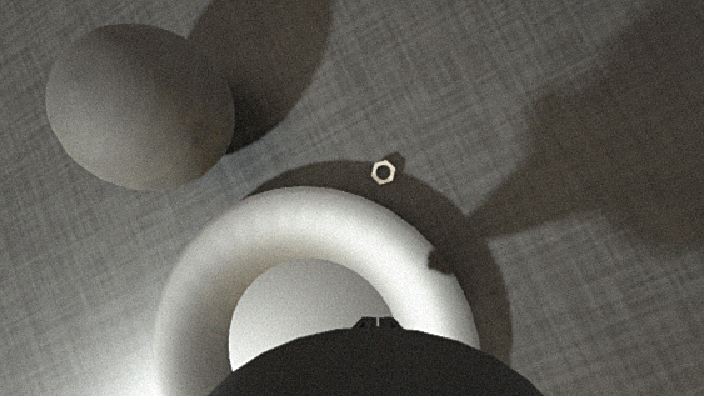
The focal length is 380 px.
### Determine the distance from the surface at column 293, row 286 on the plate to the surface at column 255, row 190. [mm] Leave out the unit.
50

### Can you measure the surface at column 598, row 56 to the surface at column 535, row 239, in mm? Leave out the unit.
80

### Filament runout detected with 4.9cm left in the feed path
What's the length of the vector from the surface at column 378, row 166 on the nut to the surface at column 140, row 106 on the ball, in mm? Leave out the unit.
93

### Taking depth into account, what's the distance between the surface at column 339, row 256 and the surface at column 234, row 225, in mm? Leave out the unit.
50

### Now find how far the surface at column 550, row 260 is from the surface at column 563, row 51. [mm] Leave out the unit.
88

